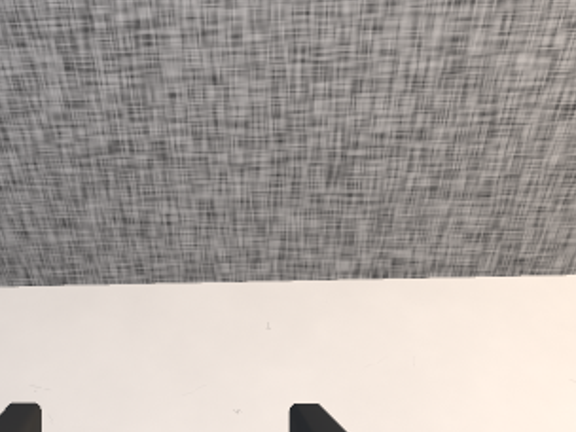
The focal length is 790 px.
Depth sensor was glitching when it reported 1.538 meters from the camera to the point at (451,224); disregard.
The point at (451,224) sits 0.857 meters from the camera.
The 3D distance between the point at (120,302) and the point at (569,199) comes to 0.519 meters.
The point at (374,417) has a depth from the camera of 0.446 meters.
